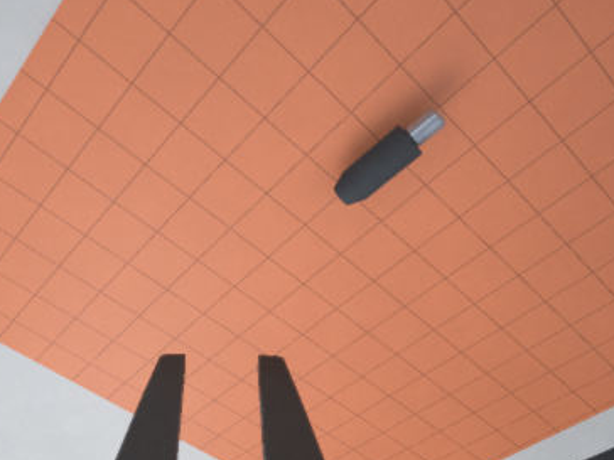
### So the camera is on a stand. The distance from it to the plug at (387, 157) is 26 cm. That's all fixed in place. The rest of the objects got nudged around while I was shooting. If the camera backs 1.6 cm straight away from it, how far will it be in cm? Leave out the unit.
27.6

